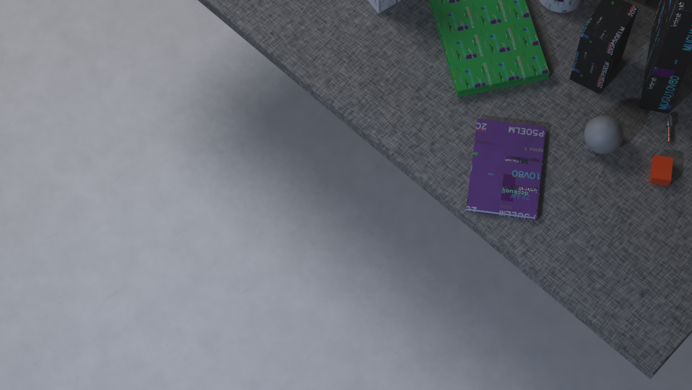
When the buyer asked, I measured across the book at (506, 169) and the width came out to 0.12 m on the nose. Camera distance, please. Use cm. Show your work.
Actual size ≈ 12.0 cm (your figure)
Edge pixels: (472, 164), (541, 173)
Size in the image = √((541 − 472)² + (173 − 164)²) = 70 px
Focal length ≈ 1190 px
Depth = focal length × actual size / size in the image = 1190 × 12.0 / 70 = 204.0 cm
